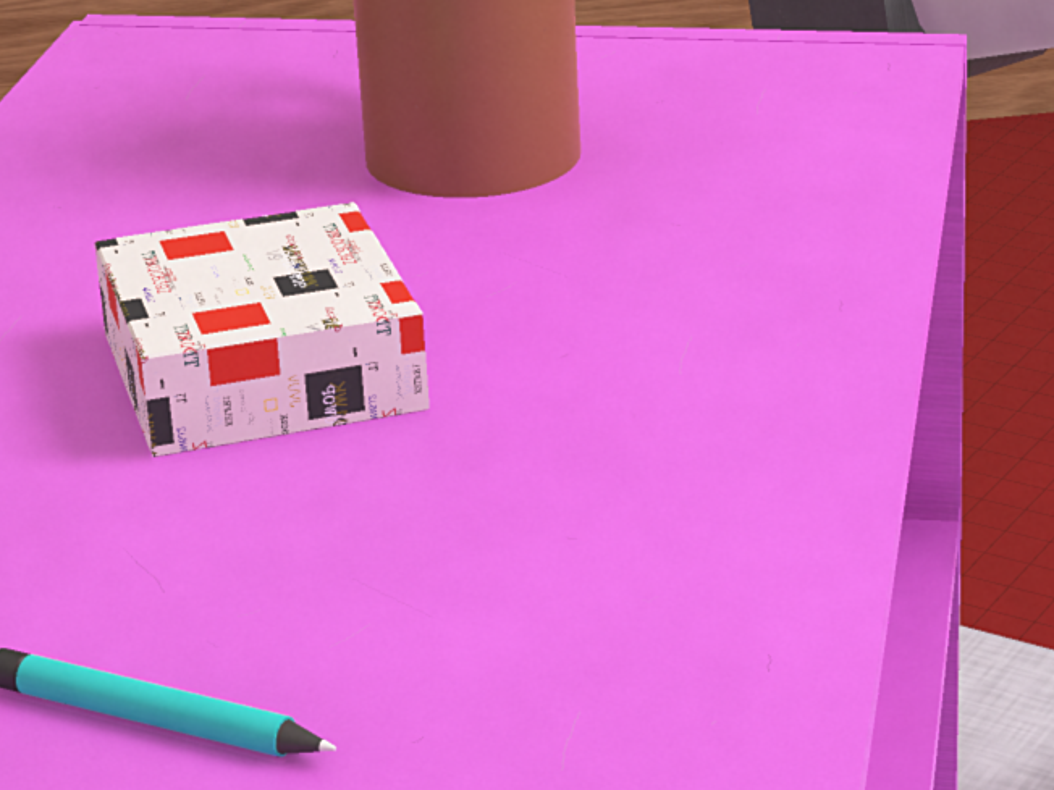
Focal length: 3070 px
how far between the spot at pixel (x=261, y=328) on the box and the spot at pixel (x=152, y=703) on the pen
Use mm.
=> 147 mm
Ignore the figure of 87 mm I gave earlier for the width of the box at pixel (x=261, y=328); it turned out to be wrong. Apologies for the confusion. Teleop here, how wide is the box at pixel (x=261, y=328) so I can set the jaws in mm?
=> 83 mm
